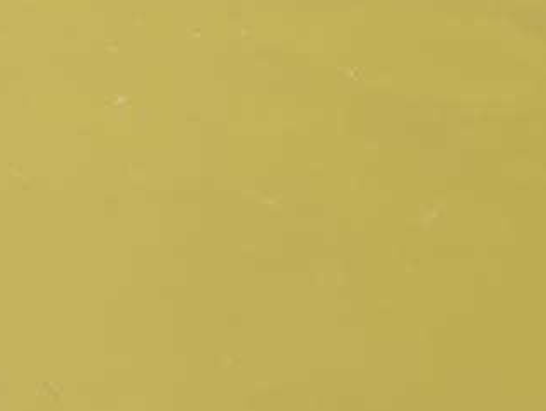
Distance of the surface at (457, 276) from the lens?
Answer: 17.4 centimetres or so.
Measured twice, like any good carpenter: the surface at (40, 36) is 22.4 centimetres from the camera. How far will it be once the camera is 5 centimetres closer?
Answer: Going by the figure you gave, it's 17.4 centimetres.
